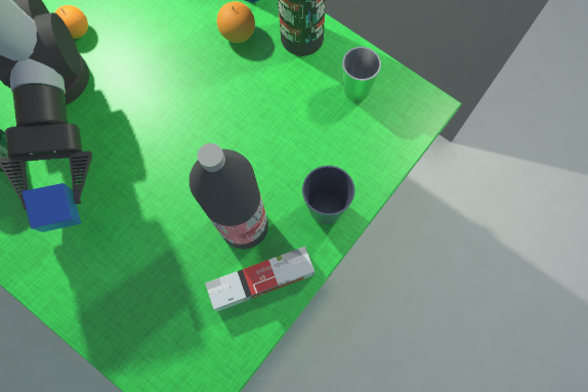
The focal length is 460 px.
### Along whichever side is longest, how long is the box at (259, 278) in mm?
Probably 178 millimeters.

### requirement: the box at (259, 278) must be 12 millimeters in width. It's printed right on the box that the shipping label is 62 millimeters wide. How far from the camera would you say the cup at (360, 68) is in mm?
That's 890 millimeters.

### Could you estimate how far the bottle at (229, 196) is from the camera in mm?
595 millimeters or so.

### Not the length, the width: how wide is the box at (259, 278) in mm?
50 millimeters or so.

